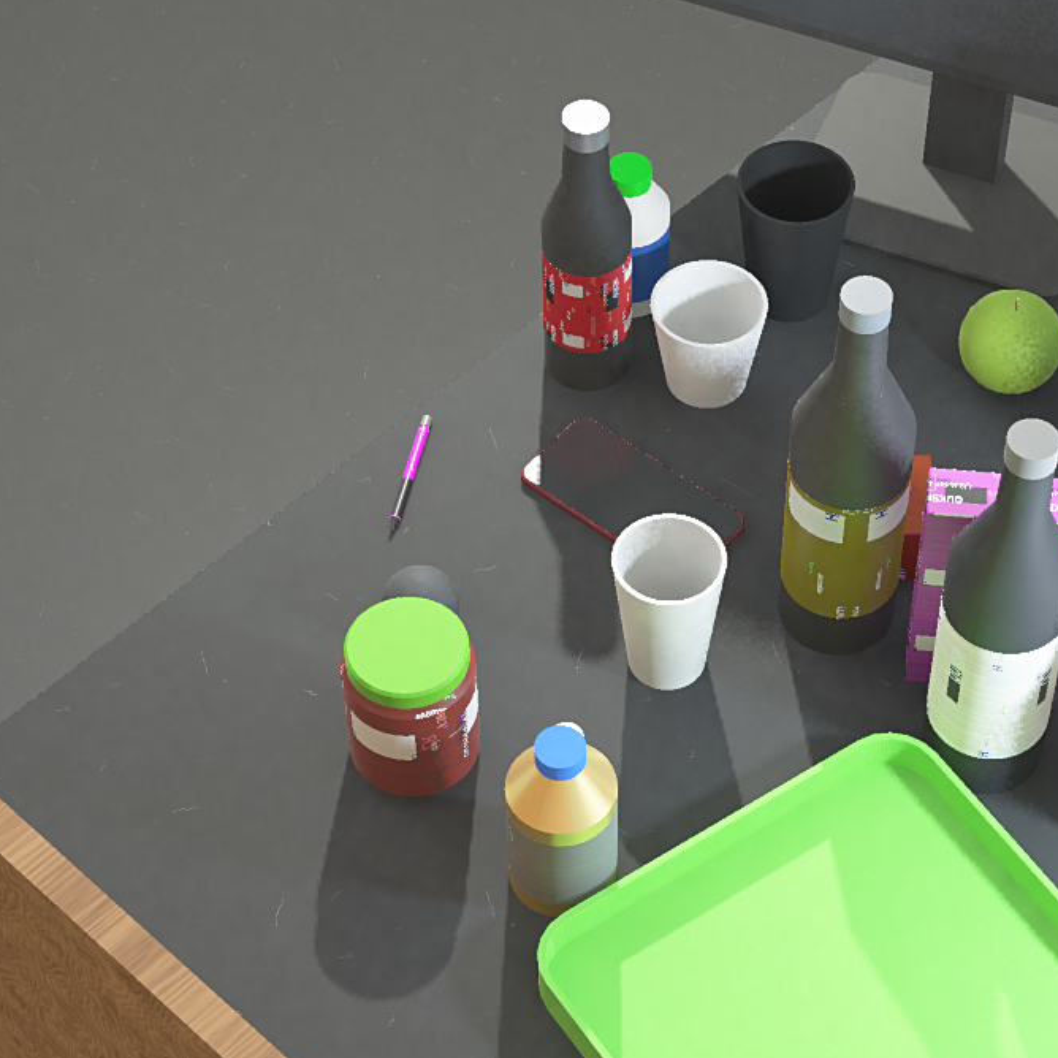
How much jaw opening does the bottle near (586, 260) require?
Around 0.06 meters, I'd say.
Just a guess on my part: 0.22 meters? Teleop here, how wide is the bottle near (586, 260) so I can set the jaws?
The bottle near (586, 260): about 0.06 meters.
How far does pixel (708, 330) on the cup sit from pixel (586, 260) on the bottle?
Roughly 0.14 meters in a straight line.
